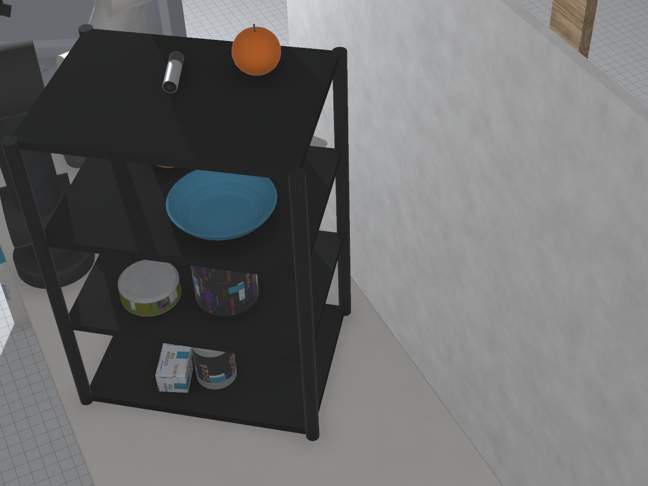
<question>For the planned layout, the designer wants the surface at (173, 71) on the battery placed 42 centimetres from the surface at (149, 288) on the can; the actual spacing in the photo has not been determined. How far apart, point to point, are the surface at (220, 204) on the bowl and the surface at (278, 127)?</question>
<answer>roughly 18 centimetres</answer>
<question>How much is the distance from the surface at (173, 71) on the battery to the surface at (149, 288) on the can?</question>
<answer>roughly 32 centimetres</answer>
